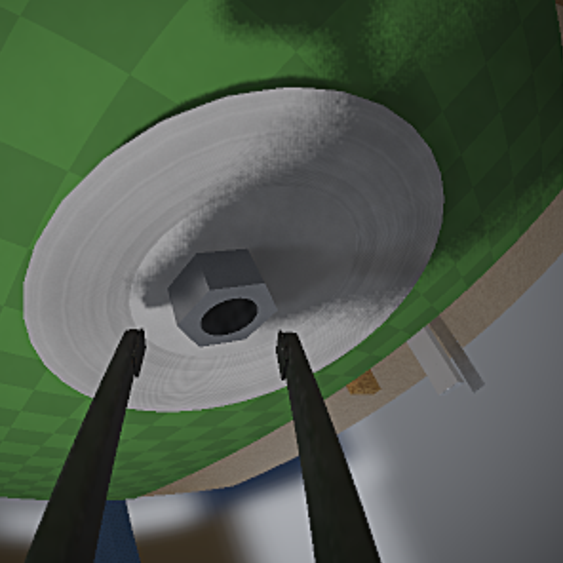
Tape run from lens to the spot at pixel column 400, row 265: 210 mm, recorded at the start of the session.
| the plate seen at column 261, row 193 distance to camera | 141 mm |
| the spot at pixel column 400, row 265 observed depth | 210 mm |
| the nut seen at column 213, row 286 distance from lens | 140 mm |
